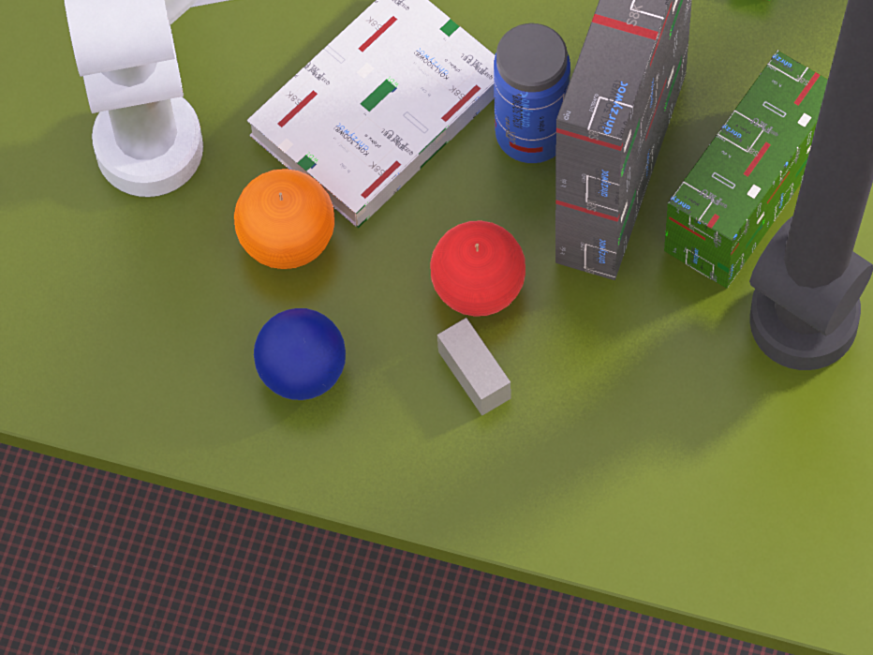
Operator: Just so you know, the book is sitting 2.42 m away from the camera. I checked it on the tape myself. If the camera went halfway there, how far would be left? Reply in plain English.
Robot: That comes to 1.21 m.
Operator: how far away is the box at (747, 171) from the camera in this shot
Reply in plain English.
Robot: Depth: 2.34 m.
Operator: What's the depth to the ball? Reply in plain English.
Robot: It's 2.3 m away.
